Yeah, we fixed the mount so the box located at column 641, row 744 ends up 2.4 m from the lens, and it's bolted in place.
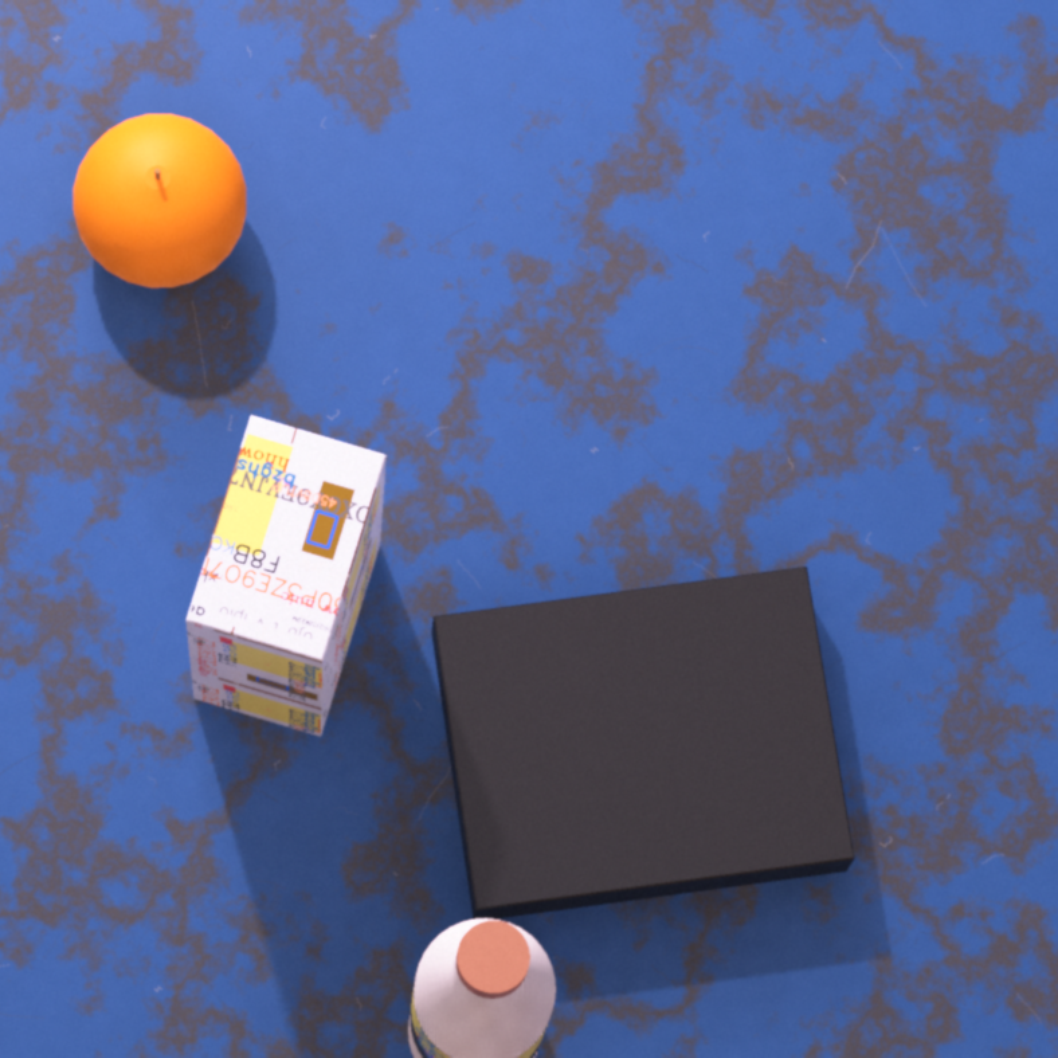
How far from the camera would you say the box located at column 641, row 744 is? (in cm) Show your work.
Depth ≈ 240.0 cm (as stated)
No estimate is needed, so the answer is 240.0 cm.
